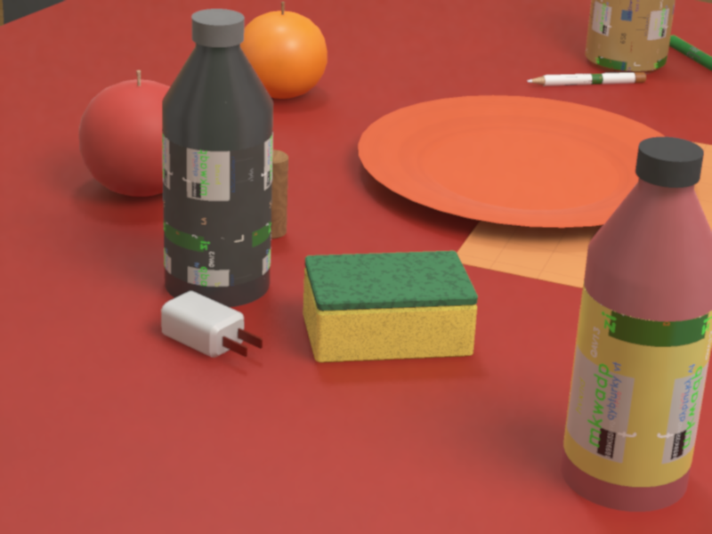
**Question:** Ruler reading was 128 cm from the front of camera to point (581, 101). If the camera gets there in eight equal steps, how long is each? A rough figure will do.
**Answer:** 16 cm

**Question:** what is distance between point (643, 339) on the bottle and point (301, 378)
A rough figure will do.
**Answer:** 22 cm

